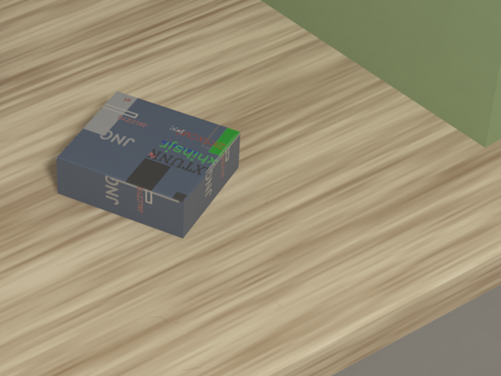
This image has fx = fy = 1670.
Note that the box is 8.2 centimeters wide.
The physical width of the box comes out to 8.2 centimeters.
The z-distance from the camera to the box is 87.1 centimeters.
